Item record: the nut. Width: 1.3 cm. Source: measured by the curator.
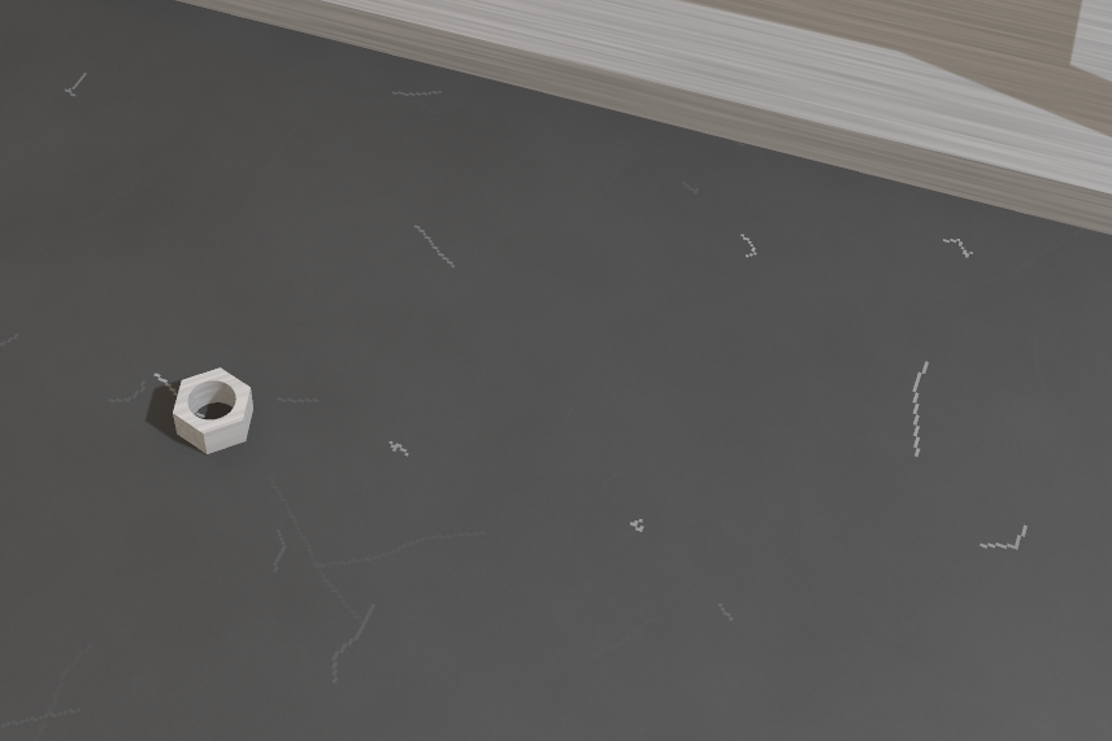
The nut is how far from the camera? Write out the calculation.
Actual size ≈ 1.3 cm (as stated)
Endpoints: (175, 422), (250, 399)
Size in pixels = √((250 - 175)² + (422 - 399)²) = 78 px
Focal length ≈ 1700 px
Depth = focal length · actual size / size in pixels = 1700 · 1.3 / 78 = 28.3 cm
